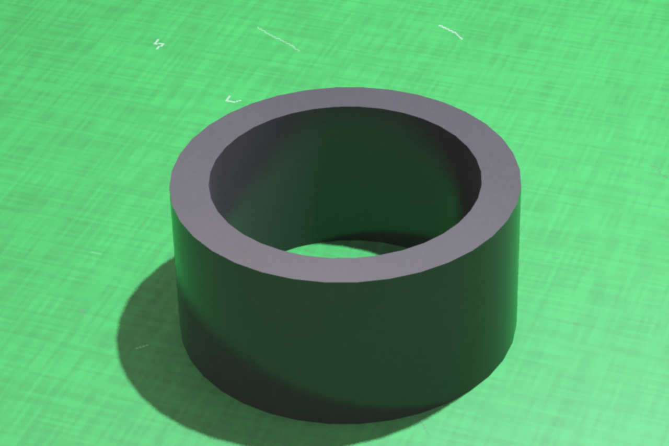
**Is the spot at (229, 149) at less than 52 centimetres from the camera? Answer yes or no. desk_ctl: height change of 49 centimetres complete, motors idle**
No

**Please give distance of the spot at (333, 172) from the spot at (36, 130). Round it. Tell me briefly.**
Around 12 centimetres, point to point.

